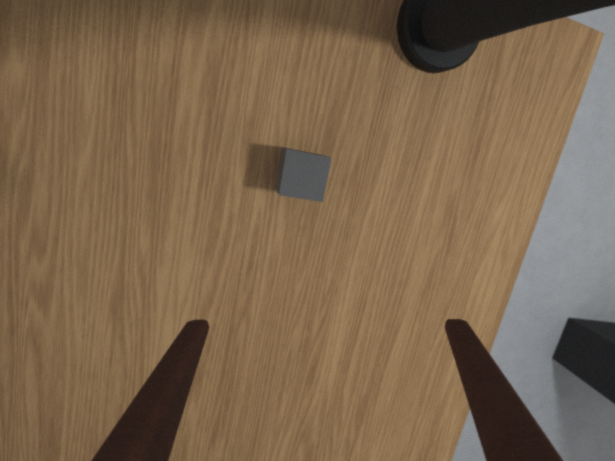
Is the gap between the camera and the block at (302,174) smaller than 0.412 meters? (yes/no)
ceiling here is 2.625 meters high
Yes
